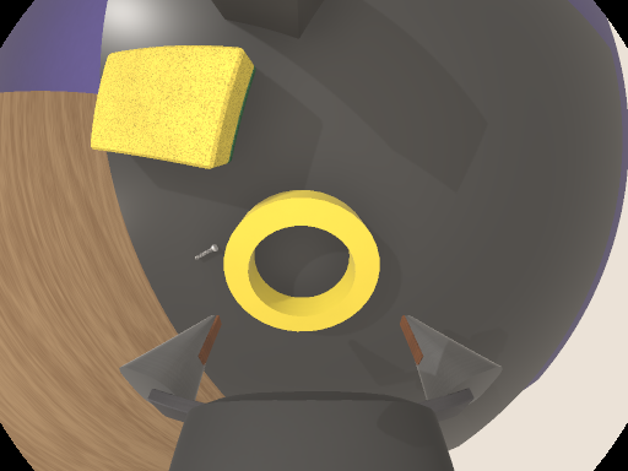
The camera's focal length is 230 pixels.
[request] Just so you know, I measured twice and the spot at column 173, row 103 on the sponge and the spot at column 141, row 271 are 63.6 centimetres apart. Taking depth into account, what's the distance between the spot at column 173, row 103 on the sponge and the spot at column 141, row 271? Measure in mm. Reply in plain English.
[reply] 636 mm
